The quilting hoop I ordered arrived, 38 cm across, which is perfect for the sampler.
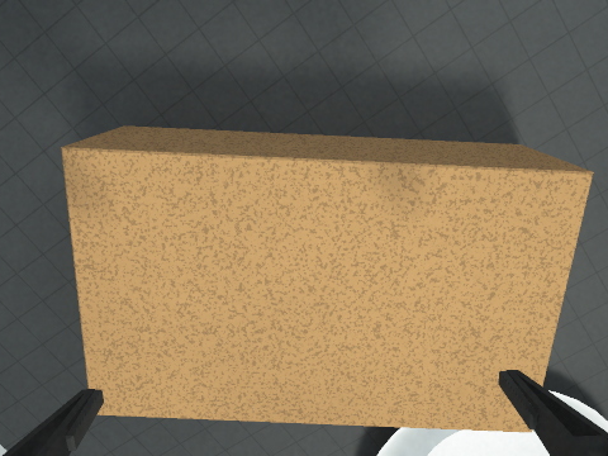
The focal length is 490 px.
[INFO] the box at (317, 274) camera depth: 19 cm.
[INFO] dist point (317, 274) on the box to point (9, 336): 19 cm.
